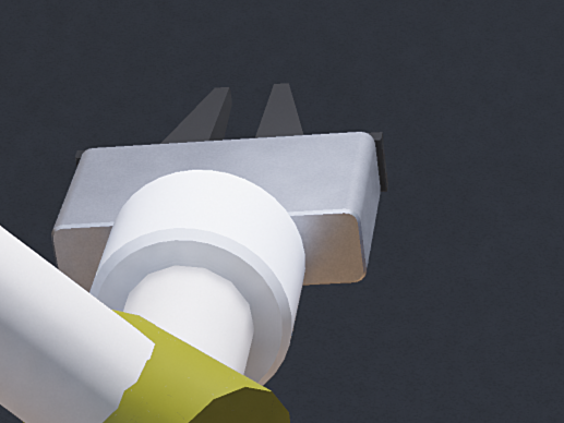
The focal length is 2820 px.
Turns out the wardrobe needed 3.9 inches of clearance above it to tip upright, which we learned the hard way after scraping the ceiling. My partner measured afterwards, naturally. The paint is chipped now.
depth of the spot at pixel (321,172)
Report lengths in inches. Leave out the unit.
39.8
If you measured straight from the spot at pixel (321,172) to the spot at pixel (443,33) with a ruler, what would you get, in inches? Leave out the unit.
104.8
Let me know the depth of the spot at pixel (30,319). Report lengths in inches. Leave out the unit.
33.9
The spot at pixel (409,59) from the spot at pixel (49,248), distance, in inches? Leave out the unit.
29
